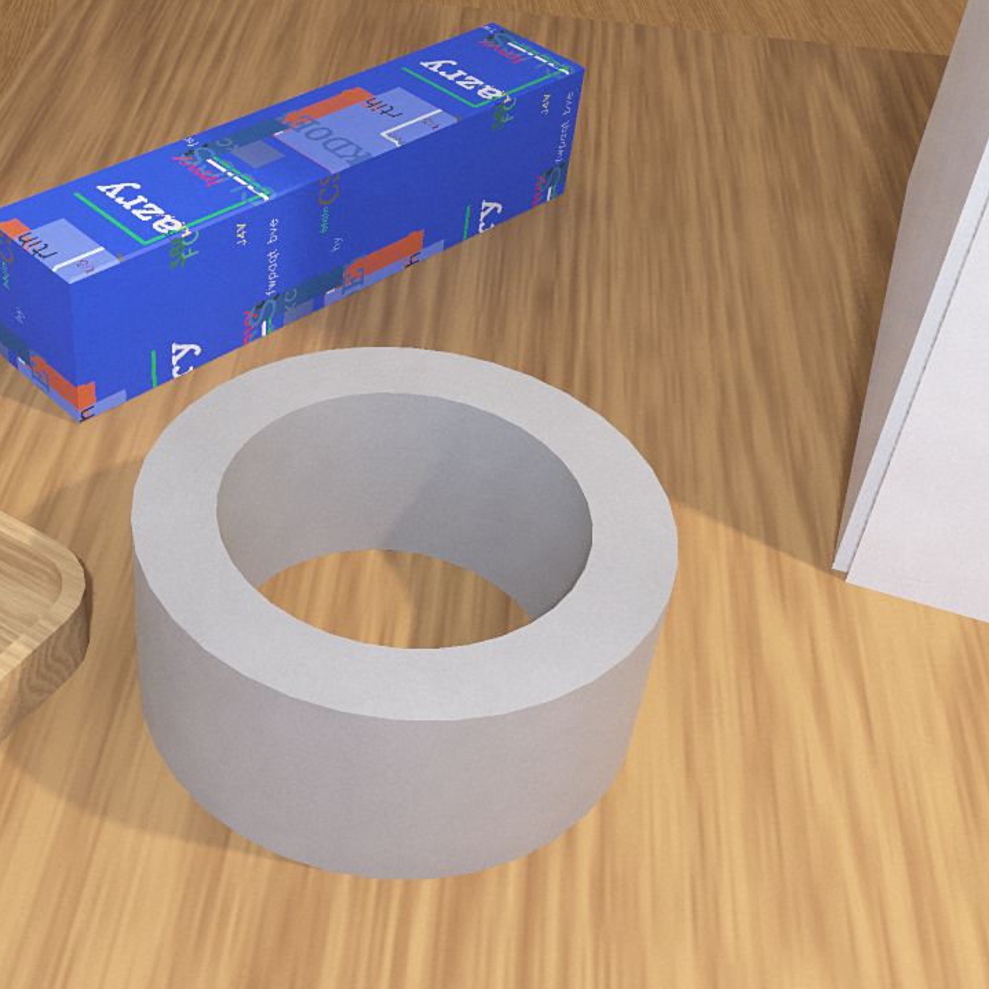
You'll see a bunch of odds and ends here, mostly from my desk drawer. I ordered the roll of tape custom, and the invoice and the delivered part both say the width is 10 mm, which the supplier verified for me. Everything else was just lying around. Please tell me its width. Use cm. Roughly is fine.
About 10 centimeters, going by the photo. Is 10 mm a typo?

